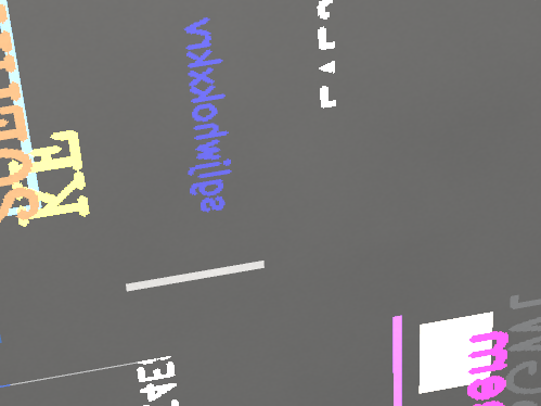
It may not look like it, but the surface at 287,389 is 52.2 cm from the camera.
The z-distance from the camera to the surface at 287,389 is 52.2 cm.
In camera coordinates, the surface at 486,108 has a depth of 46.6 cm.
